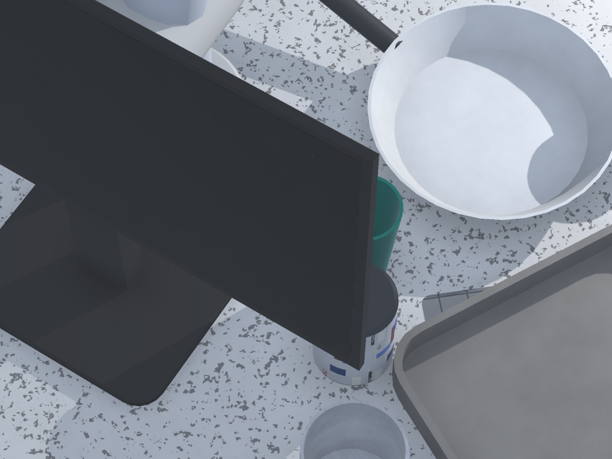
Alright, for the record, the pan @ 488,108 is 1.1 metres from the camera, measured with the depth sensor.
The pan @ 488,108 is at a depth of 1.1 metres.
